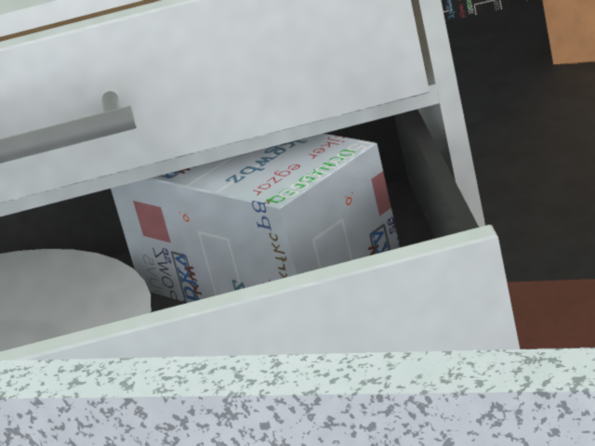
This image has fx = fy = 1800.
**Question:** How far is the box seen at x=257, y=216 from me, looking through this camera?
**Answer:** Approximately 33.1 inches

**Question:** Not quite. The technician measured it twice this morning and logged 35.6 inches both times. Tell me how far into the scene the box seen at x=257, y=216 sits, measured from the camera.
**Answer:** 35.6 inches

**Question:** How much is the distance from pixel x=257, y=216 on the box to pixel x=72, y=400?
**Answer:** Approximately 14.6 inches

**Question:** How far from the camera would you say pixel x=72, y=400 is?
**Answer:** Approximately 21.3 inches

